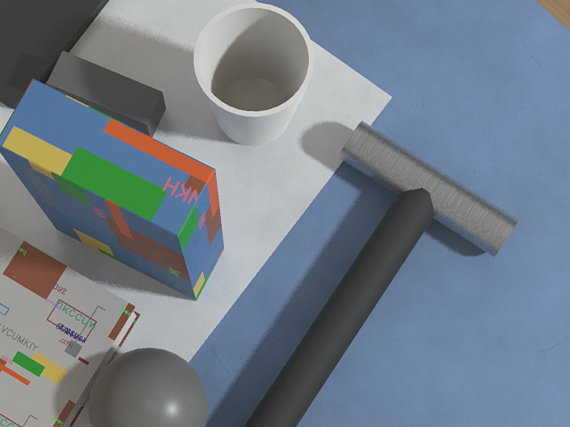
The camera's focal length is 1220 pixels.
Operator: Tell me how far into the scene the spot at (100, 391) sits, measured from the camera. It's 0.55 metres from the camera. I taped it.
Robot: 0.55 metres.
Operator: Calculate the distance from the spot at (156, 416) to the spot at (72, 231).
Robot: 0.107 metres.
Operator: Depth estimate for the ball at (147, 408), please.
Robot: 0.539 metres.
